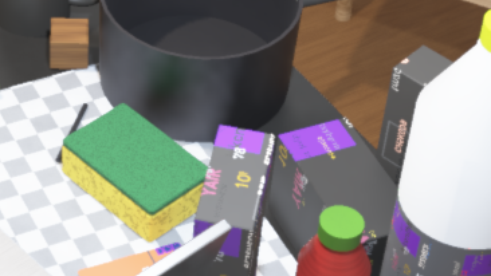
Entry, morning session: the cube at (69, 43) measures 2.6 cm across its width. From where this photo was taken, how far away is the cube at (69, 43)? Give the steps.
Physical size ≈ 2.6 cm (your figure)
Edge pixels: (51, 44), (87, 44)
Size in pixels = 87 − 51 = 36 px
Focal length ≈ 1600 px
Distance = focal length × physical size ÷ size in pixels = 1600 × 2.6 ÷ 36 = 115.6 cm
